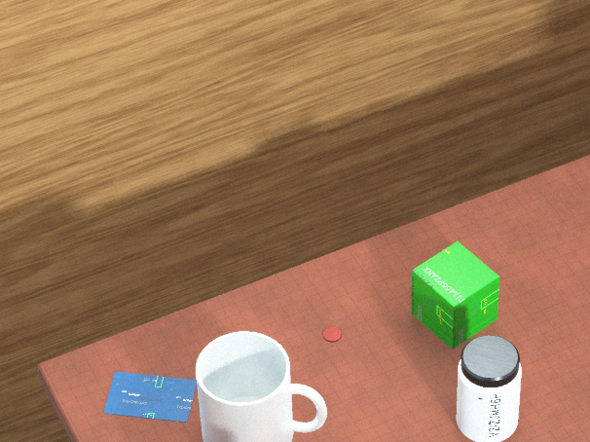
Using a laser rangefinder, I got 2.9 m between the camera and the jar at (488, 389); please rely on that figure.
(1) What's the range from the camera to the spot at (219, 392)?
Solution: 3.02 m.
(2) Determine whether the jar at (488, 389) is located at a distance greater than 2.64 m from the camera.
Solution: Yes.
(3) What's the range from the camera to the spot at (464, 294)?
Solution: 3.05 m.
